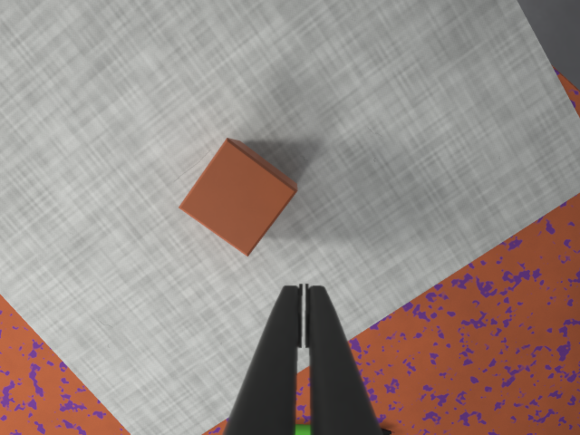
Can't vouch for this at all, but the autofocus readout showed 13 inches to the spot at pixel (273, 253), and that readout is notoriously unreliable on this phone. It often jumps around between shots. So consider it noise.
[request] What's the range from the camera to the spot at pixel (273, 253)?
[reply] 9.7 inches
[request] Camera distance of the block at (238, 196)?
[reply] 7.4 inches
